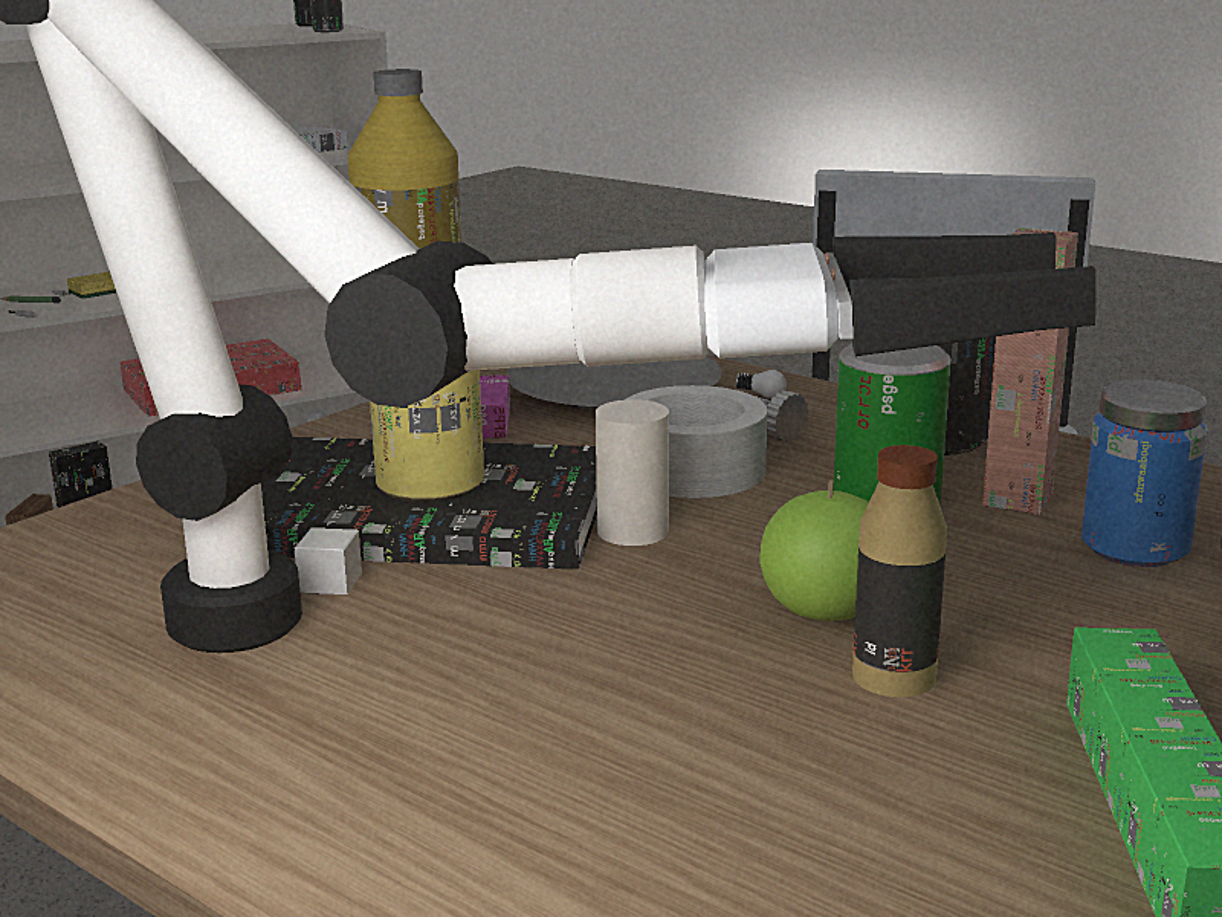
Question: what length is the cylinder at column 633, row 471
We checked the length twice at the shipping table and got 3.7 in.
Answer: 3.7 in

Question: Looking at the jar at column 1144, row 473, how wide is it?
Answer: approx. 2.6 in

